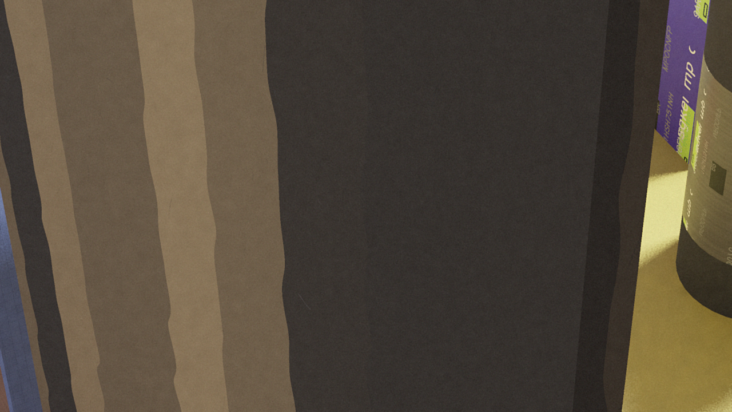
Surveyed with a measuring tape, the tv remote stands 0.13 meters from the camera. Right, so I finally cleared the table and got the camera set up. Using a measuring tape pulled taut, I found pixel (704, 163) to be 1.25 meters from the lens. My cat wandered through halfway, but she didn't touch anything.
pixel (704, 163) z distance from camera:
1.25 meters
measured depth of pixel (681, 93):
1.4 meters
